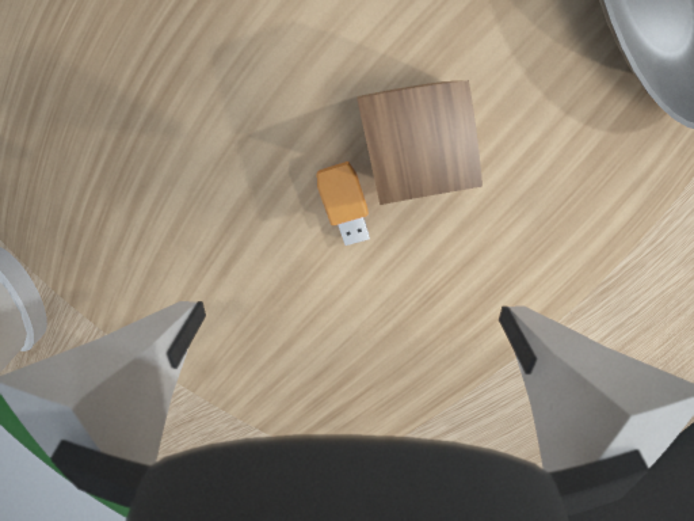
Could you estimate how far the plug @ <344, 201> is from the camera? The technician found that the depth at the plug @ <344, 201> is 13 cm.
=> 13 cm
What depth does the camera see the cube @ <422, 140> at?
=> 10 cm
